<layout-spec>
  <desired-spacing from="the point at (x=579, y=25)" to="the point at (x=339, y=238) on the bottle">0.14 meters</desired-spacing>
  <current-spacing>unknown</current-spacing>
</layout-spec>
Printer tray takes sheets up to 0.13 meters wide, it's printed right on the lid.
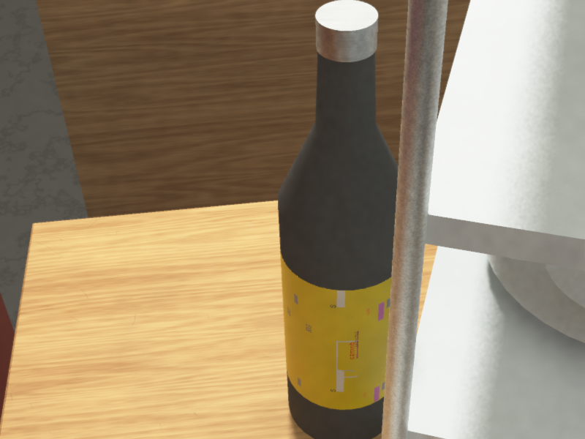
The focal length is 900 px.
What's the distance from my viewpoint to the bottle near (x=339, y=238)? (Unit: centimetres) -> 47.8 cm
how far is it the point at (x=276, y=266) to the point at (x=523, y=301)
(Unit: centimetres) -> 29.7 cm
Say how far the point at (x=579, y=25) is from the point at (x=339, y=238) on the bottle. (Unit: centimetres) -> 16.1 cm
